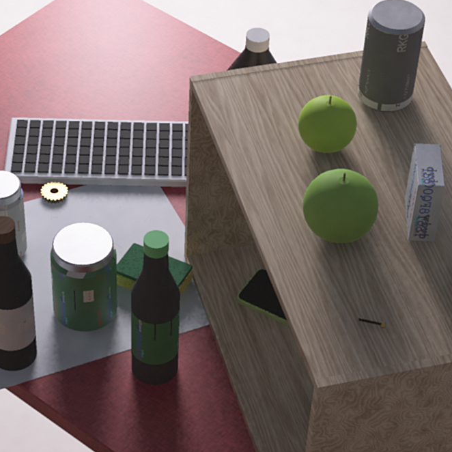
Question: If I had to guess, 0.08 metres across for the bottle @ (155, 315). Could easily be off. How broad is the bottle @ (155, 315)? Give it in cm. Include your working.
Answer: Depth ~ 188.6 cm
Edge pixels: (131, 307), (179, 307)
Size in pixels = 179 - 131 = 48 px
Focal length ~ 1560 px
Physical size = depth * size in pixels / focal length = 188.6 * 48 / 1560 = 5.8 cm
